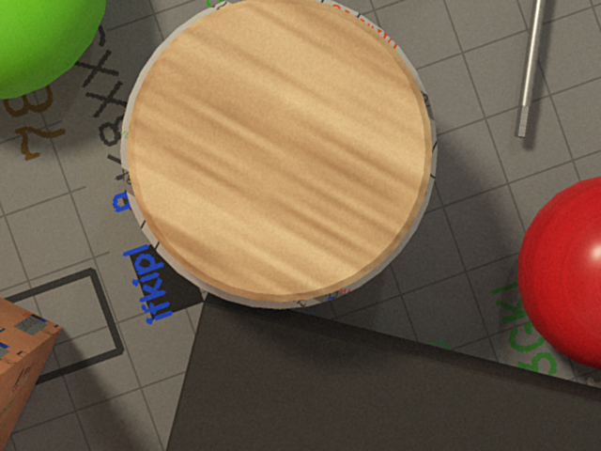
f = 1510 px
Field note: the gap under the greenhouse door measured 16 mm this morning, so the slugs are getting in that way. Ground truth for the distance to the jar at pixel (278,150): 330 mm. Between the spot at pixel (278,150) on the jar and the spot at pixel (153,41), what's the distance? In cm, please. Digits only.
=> 10.1
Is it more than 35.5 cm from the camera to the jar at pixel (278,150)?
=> no
